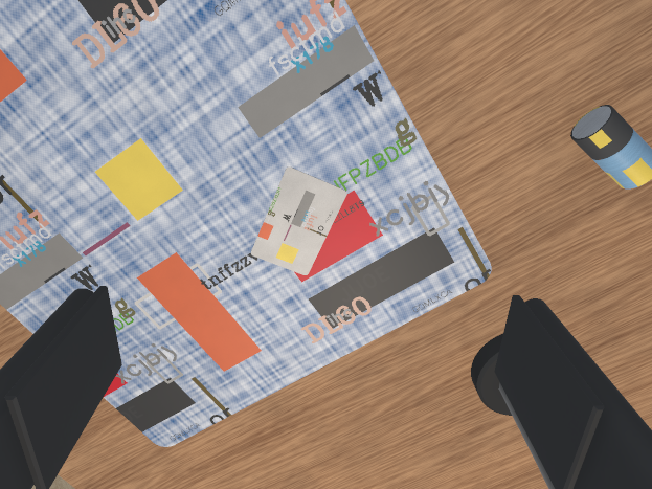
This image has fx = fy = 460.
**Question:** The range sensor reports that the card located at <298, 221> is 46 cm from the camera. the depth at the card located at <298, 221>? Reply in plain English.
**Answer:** Measured from the camera, the card located at <298, 221> is 46 cm away.

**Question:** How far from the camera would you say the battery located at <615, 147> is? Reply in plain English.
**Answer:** Seen from the camera, the battery located at <615, 147> lies at a depth of 39.9 cm.

